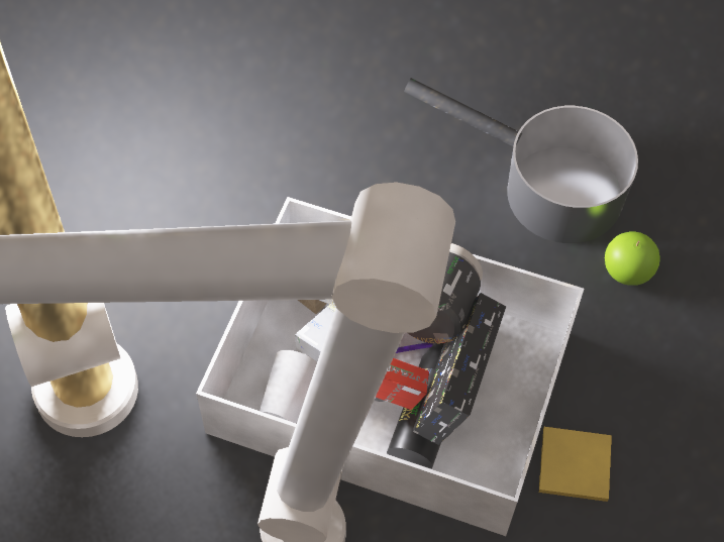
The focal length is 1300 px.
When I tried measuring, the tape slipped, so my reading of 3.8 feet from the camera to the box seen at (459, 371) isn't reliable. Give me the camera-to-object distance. 5 feet
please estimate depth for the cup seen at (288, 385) 5.3 feet
